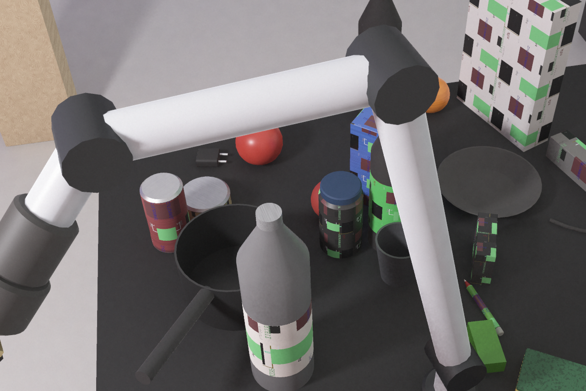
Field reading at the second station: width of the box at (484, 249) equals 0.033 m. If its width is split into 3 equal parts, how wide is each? 0.011 m
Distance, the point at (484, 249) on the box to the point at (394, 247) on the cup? approximately 0.136 m
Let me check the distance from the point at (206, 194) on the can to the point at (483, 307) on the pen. approximately 0.48 m
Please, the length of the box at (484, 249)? approximately 0.11 m
